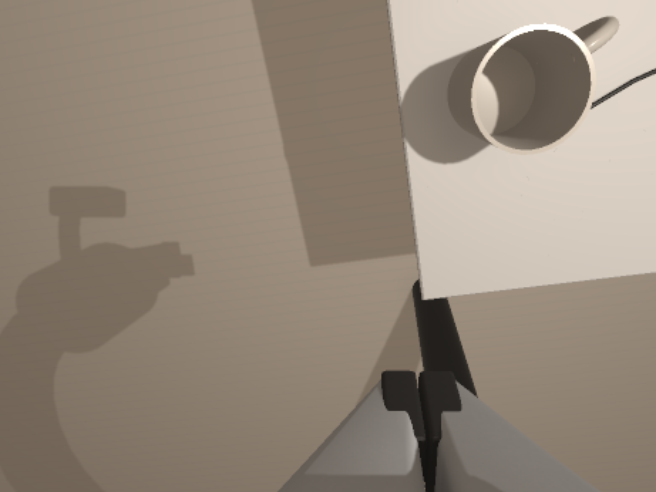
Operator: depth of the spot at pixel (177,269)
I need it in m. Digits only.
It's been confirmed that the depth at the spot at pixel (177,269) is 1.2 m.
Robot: 1.2
